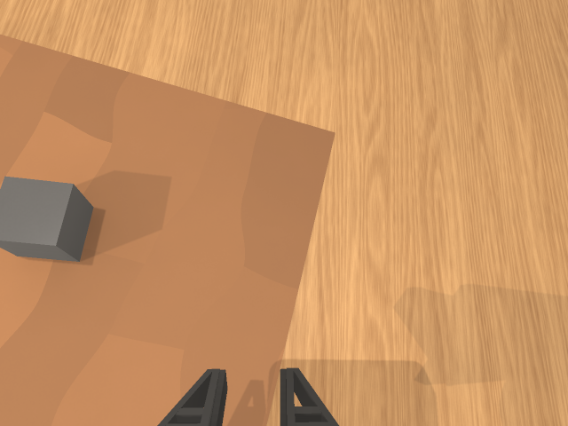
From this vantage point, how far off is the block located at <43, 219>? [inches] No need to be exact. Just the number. 6
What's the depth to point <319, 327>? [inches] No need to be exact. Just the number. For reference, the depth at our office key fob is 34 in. 7
